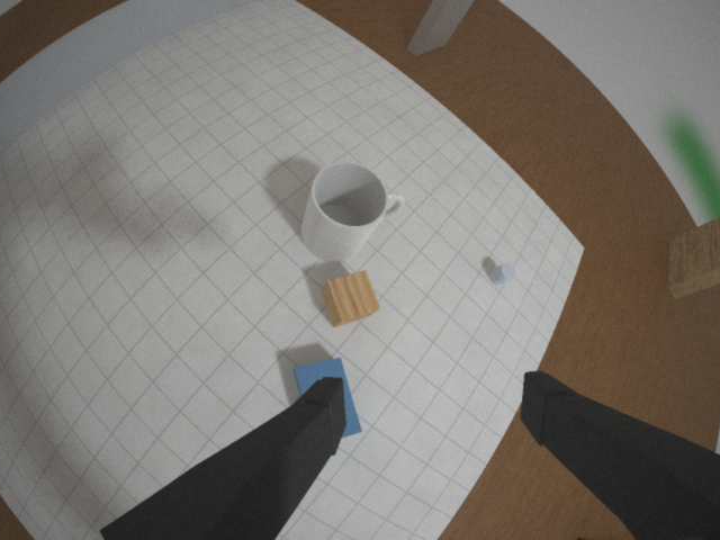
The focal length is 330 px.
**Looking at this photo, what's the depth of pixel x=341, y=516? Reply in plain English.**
I'd estimate 12.1 inches.

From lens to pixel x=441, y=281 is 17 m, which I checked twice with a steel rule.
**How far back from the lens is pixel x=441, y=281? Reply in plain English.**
I think there's been a mix-up: it looks like 17.3 inches, not 17 m.

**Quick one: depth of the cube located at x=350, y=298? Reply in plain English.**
Around 13.8 inches.

